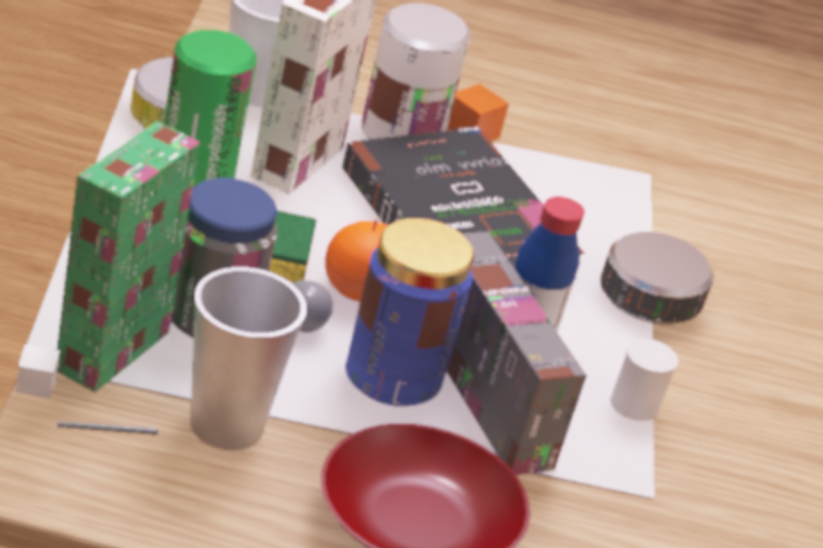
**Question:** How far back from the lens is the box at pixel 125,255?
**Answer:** ~1.4 m

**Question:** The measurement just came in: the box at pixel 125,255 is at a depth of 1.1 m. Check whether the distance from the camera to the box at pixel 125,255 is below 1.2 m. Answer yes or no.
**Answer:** Yes

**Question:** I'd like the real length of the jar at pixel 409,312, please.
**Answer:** ~0.11 m

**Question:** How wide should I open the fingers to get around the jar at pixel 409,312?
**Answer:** ~0.06 m

